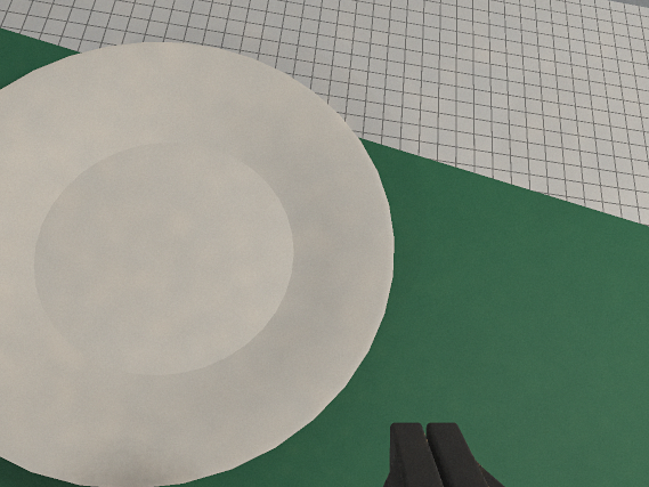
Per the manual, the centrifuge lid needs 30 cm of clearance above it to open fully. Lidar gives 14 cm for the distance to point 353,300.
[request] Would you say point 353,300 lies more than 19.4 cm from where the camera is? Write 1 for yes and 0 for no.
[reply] 0
